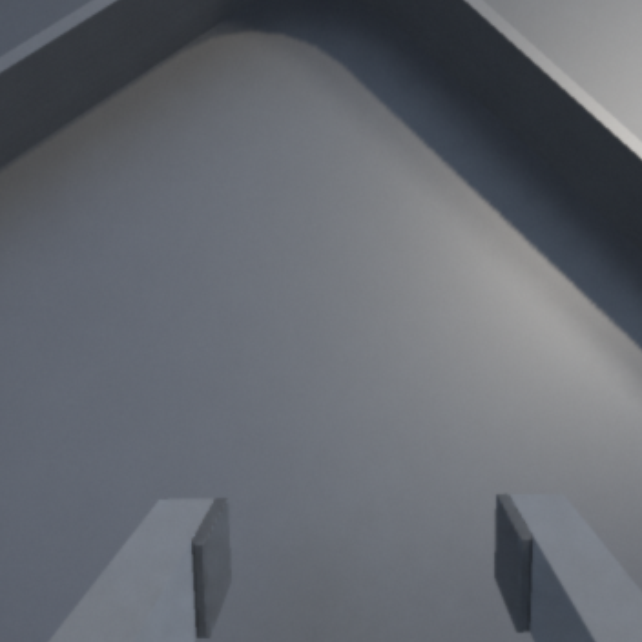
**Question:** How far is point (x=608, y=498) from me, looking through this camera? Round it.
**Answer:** 21 cm.

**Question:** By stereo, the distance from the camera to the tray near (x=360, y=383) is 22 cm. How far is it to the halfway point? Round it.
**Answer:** 11 cm.

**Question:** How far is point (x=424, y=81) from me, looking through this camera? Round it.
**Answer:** 26 cm.

